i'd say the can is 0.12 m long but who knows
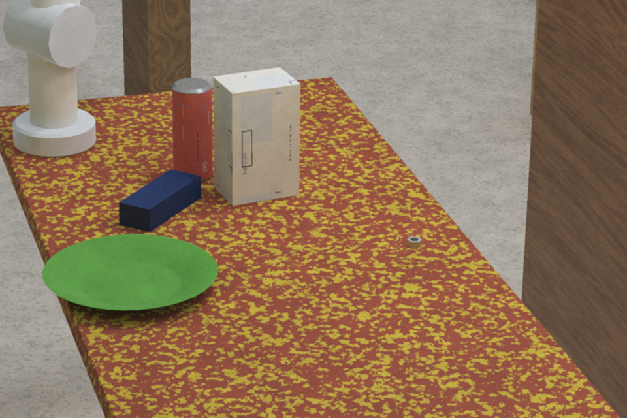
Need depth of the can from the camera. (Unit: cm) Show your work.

Actual span ≈ 12.7 cm
Opposite edges: (191, 77), (192, 173)
Span in the image = √((192 − 191)² + (173 − 77)²) = 96 px
Focal length ≈ 2080 px
Distance = focal length × actual span / span in the image = 2080 × 12.7 / 96 = 275.2 cm
